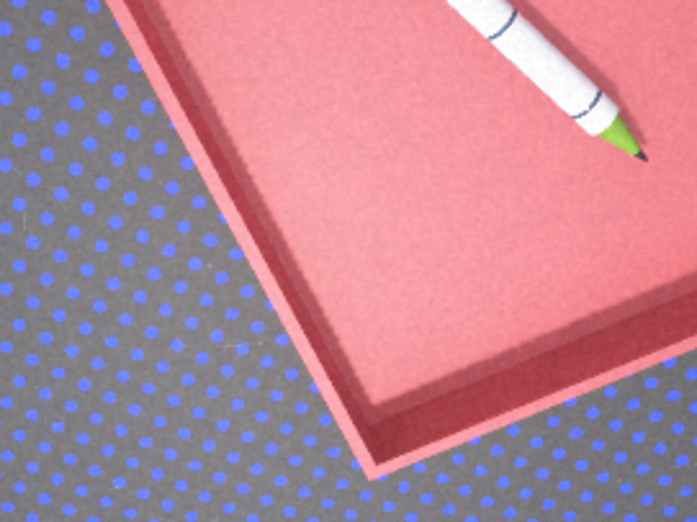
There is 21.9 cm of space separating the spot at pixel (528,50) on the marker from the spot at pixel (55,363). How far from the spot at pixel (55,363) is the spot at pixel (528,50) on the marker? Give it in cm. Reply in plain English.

Using the given value, 21.9 cm.

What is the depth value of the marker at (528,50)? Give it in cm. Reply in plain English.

49.7 cm.

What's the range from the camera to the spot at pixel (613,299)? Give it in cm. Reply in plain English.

The camera is 55.9 cm from the spot at pixel (613,299).

